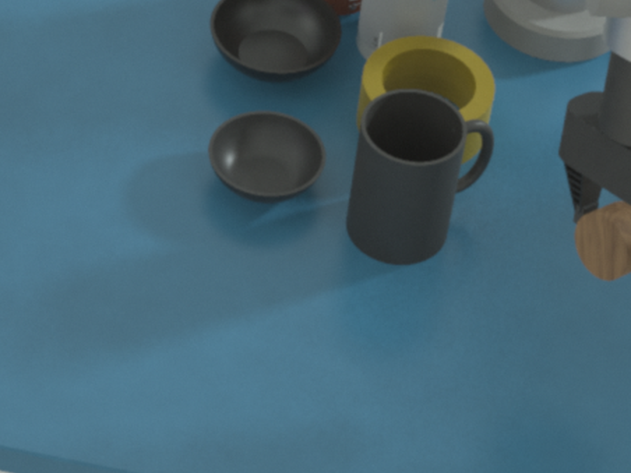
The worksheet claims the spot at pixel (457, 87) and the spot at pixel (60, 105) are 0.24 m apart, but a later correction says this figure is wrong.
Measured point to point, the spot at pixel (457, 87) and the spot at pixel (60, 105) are 0.32 m apart.
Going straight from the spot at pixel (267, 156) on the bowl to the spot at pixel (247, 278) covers 0.13 m.
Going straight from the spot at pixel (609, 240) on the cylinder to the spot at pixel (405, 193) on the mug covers 0.17 m.
